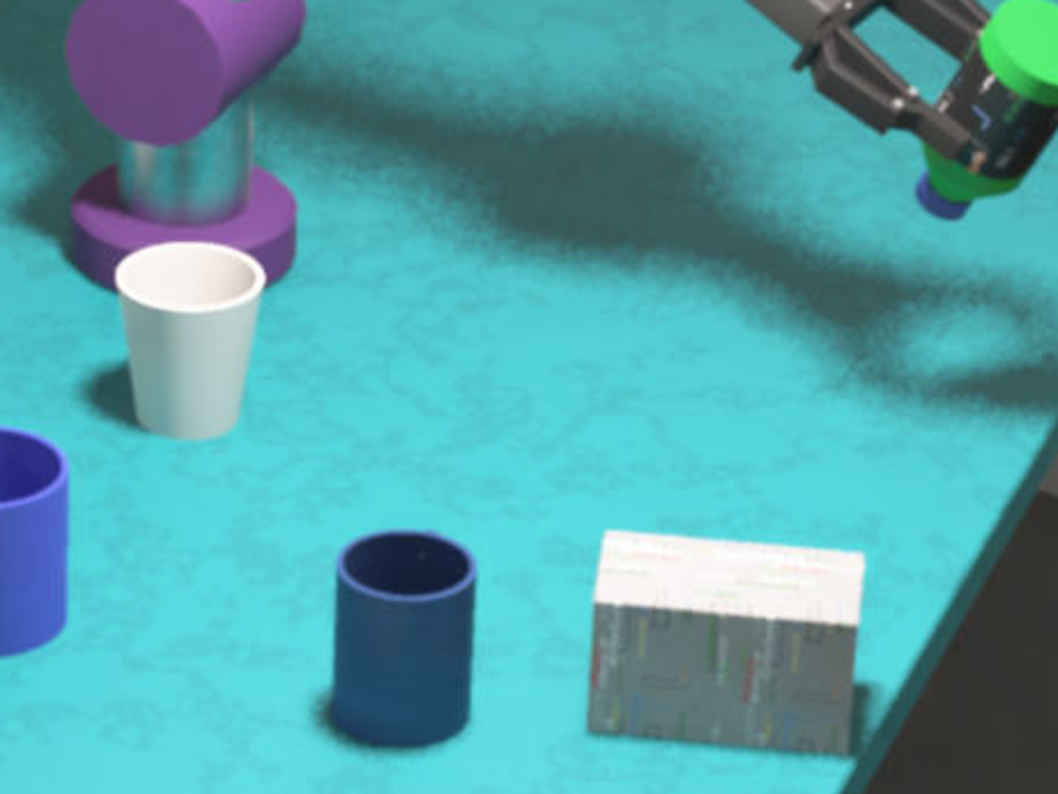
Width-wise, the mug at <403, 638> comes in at 7 centimeters.
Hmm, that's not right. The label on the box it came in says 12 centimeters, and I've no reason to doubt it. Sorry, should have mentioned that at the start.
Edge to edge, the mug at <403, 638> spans 12 centimeters.
